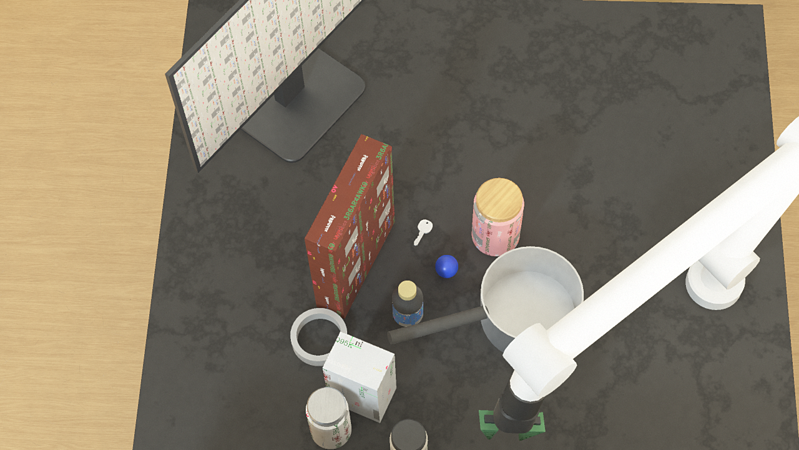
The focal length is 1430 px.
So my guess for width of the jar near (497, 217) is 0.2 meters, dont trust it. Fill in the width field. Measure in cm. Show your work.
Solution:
Distance from the camera ~ 238.3 cm
Edge pixels: (473, 214), (521, 219)
Size in the image = sqrt((521 - 473)**2 + (219 - 214)**2) = 48 px
Physical size = distance from the camera * size in the image / focal length = 238.3 * 48 / 1430 = 8.0 cm
